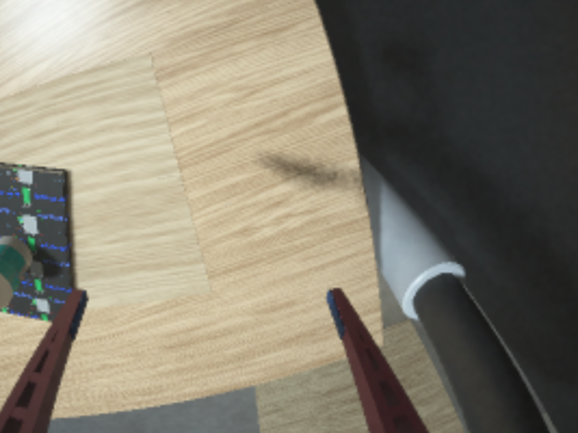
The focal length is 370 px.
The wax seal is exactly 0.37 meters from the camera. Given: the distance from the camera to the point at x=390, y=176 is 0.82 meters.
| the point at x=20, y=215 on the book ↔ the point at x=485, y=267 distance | 0.61 meters. |
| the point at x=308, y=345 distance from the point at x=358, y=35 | 0.57 meters. |
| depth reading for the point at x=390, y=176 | 0.82 meters. |
